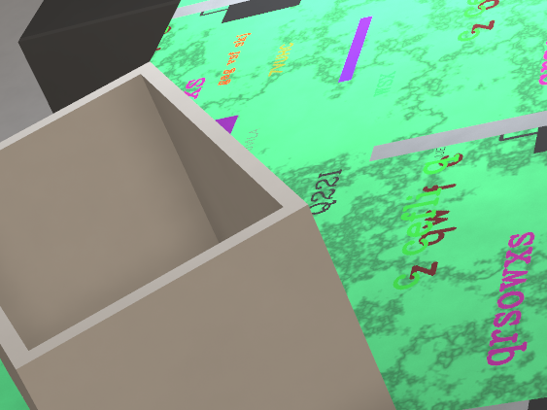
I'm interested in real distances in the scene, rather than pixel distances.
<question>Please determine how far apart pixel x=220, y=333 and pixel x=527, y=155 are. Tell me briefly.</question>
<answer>About 37.6 cm, straight-line.</answer>
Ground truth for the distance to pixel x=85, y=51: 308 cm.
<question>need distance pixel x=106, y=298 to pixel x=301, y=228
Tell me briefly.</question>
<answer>33.4 cm</answer>
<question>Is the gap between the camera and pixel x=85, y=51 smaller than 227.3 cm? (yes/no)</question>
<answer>No.</answer>
